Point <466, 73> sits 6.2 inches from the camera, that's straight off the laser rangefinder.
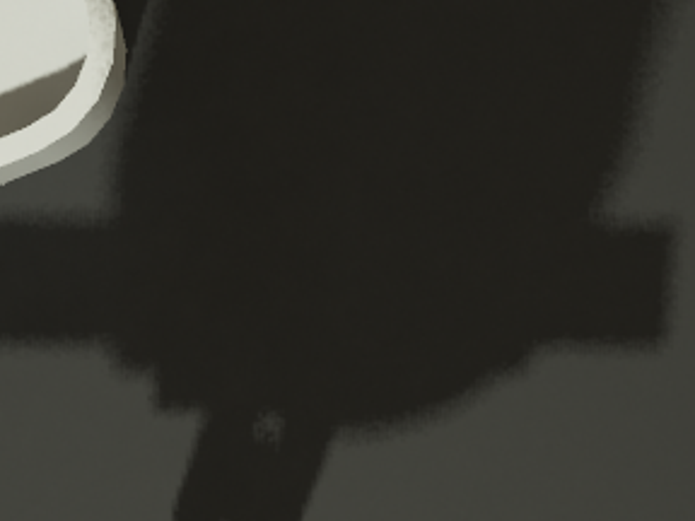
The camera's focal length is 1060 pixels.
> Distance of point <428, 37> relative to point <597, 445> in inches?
~2.6 inches
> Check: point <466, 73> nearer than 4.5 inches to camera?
no
